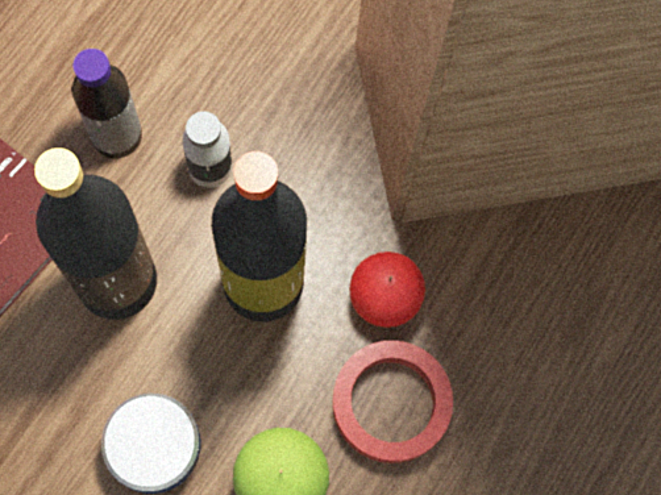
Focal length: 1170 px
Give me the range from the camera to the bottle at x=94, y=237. Approximately 881 mm
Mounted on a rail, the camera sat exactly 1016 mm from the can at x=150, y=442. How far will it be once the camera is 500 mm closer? 516 mm
